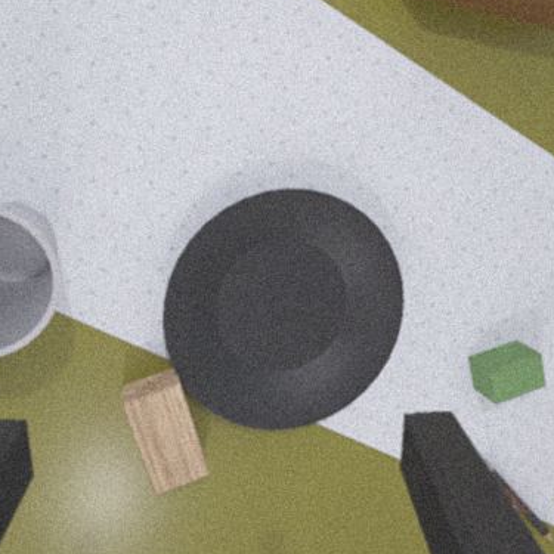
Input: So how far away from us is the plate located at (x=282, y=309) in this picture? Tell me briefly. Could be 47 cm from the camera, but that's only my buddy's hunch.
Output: 40.8 cm from the camera.
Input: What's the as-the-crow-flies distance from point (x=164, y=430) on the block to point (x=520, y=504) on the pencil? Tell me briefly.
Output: It comes to 29.3 cm.
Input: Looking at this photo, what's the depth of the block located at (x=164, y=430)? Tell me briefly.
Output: Estimated at 38.1 cm.
